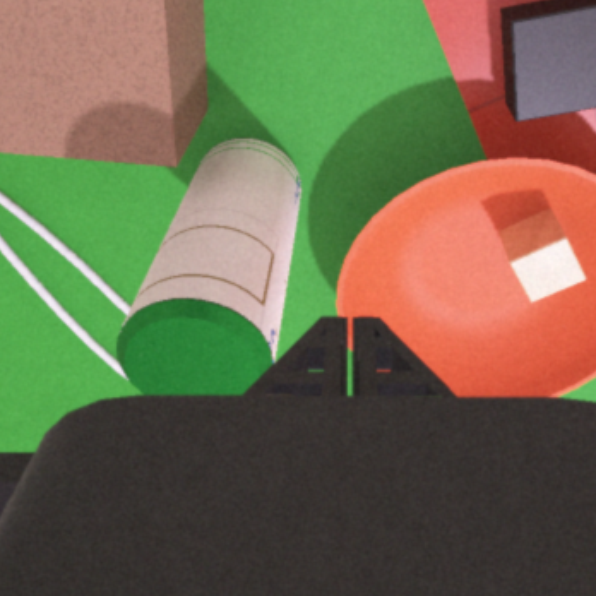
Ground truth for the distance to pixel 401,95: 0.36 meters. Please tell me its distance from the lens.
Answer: 0.36 meters
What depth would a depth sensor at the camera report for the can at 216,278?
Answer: 0.27 meters
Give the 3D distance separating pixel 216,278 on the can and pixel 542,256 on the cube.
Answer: 0.21 meters
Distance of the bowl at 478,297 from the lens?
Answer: 0.44 meters
